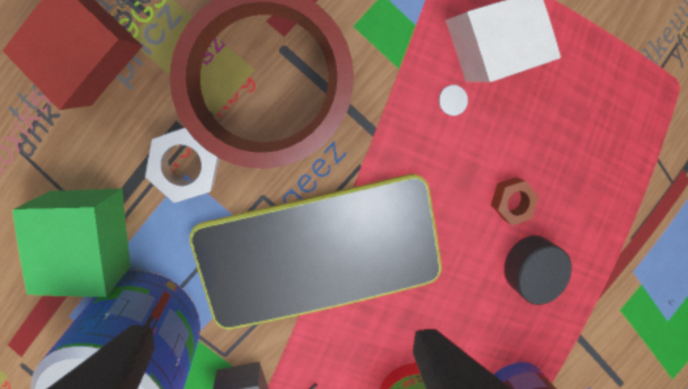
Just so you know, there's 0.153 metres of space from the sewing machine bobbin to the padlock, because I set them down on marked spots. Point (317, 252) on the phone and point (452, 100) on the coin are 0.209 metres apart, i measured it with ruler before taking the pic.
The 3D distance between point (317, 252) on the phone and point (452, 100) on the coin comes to 0.209 metres.
